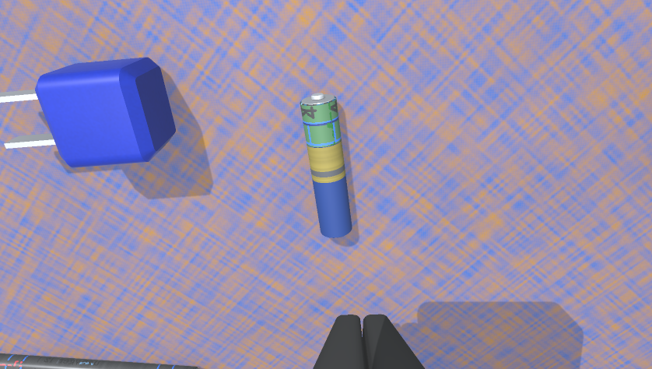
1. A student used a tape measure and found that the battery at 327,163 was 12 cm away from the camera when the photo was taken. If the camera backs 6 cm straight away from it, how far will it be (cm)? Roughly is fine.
18
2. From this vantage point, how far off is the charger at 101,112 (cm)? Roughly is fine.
10
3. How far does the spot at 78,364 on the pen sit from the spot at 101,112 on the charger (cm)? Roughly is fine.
12
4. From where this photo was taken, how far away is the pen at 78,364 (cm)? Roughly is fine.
16
